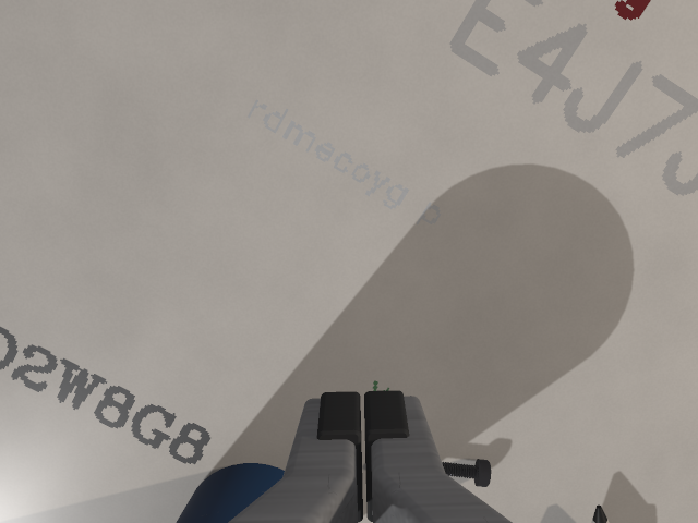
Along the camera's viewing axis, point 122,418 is 23.3cm out.
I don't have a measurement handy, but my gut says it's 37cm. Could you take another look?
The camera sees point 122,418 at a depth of 23.3cm.
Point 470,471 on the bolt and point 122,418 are 12.6cm apart.
